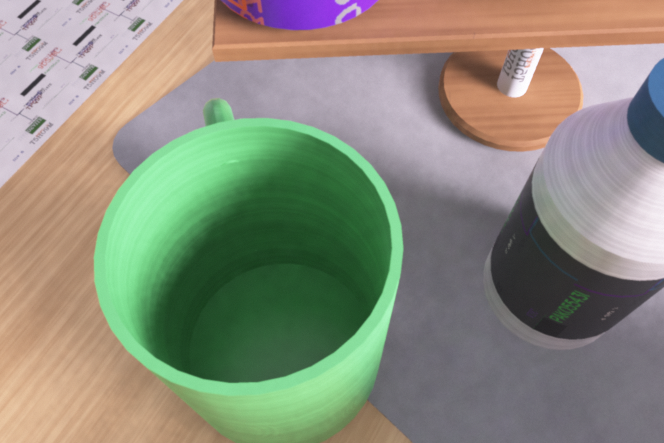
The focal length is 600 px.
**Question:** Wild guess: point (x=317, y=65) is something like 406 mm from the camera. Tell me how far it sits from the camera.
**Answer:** 330 mm.

